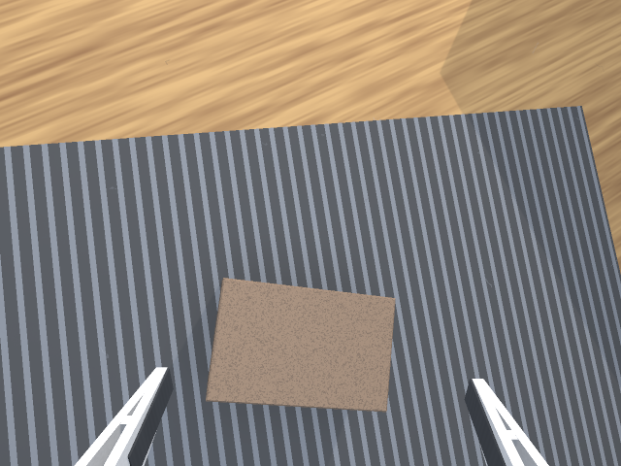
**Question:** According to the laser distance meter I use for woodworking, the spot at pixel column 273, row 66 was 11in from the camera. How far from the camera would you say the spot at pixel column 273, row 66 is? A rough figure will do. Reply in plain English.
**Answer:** Relative to the camera, the spot at pixel column 273, row 66 sits at a depth of 11in.

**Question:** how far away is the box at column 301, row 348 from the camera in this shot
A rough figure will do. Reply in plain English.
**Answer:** The camera is separated from the box at column 301, row 348 by 8in.

